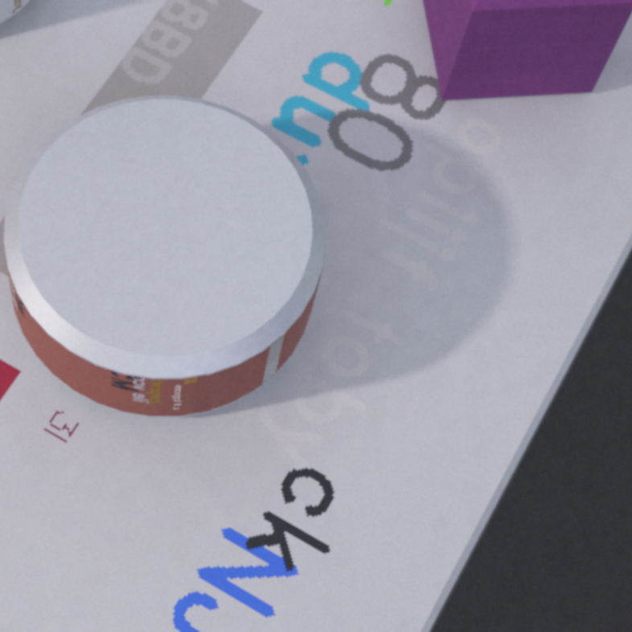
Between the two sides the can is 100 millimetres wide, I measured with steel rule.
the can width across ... 100 millimetres.
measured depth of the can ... 463 millimetres.
